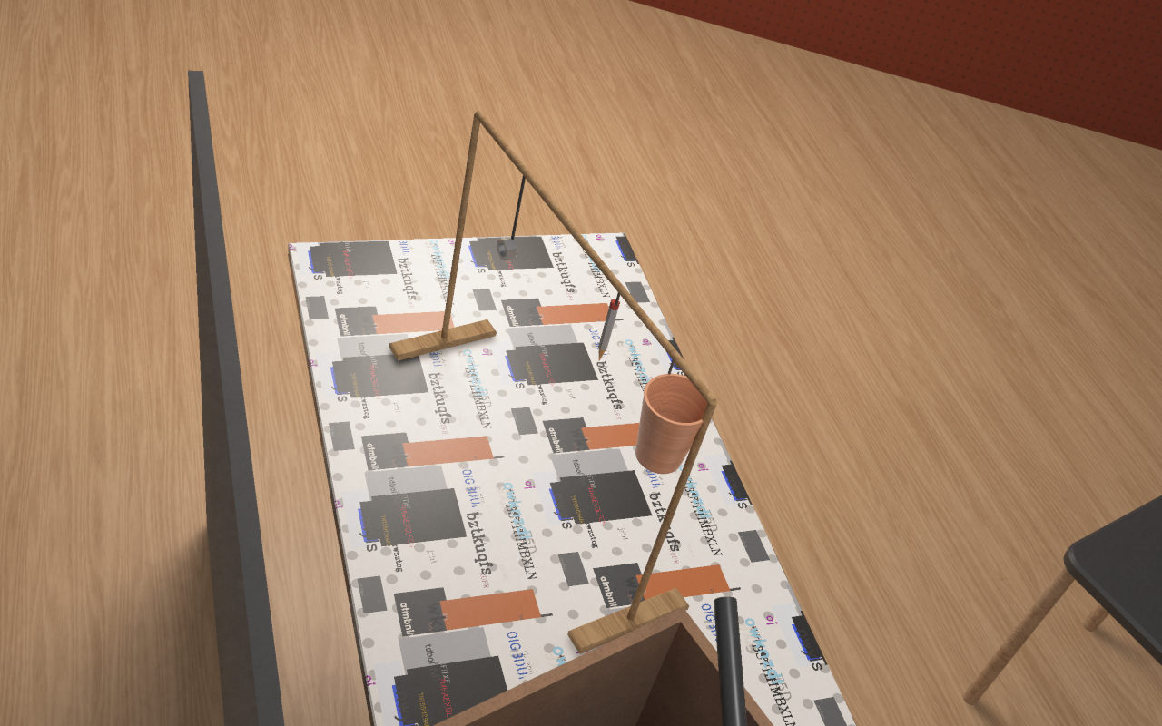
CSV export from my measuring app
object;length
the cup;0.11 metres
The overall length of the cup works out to 0.11 metres.
